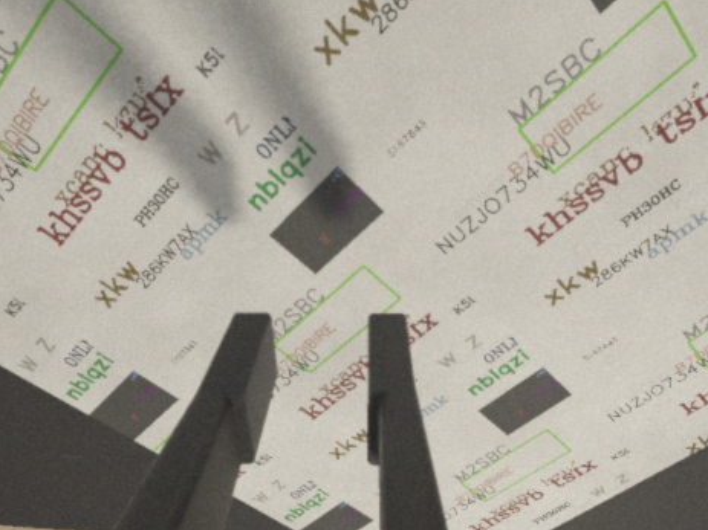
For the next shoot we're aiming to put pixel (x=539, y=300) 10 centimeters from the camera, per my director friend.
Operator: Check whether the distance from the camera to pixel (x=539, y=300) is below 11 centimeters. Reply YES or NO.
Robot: NO.
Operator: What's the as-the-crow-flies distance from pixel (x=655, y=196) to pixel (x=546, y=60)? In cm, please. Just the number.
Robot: 5
